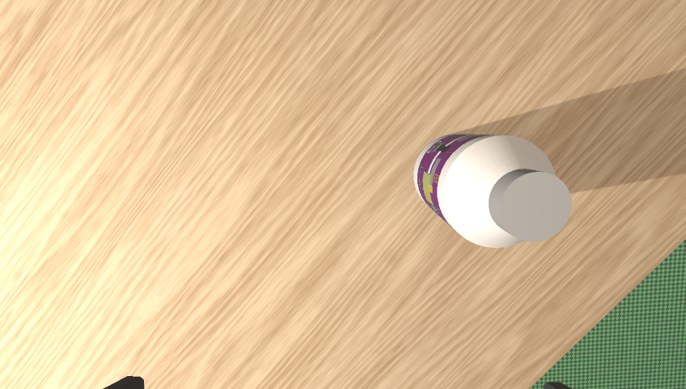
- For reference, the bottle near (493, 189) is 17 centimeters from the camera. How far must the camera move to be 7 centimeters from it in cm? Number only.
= 10
